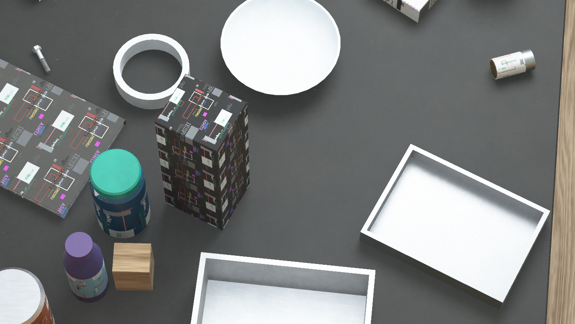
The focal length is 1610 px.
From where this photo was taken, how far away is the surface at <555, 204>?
9.7 ft
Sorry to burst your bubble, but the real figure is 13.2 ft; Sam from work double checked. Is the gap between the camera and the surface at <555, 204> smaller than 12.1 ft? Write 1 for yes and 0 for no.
0
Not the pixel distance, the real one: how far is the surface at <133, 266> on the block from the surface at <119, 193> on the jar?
0.4 ft
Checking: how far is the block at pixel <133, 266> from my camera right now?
8.1 ft
